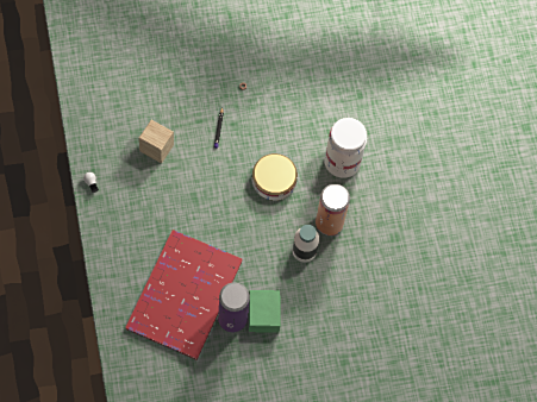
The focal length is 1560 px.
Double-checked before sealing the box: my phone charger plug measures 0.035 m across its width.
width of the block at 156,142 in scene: 0.07 m
